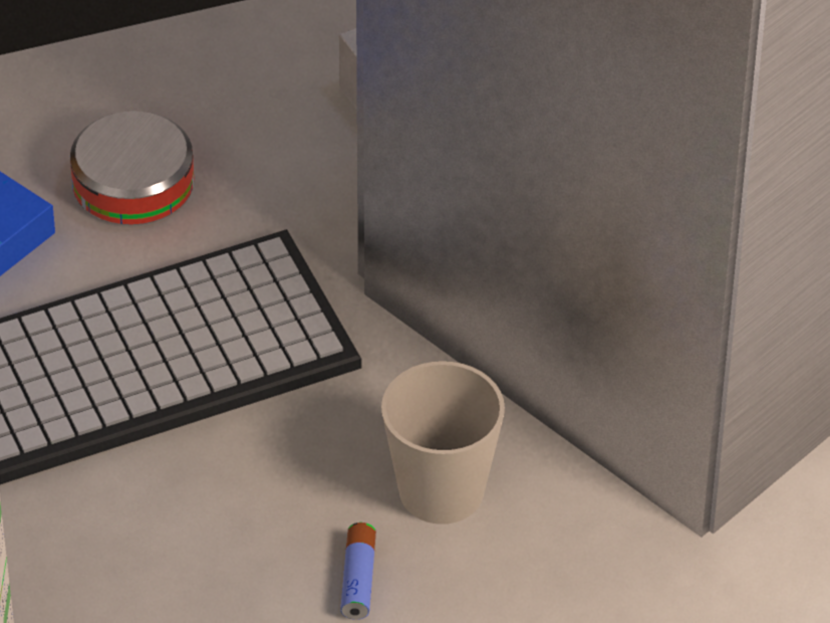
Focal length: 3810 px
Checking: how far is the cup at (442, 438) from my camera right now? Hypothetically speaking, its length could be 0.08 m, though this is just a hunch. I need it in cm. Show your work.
Actual size ≈ 10.3 cm
Endpoints: (434, 362), (465, 518)
Apparent size = √((465 - 434)² + (518 - 362)²) = 159 px
Depth = focal length × actual size / apparent size = 3810 × 10.3 / 159 = 246.8 cm
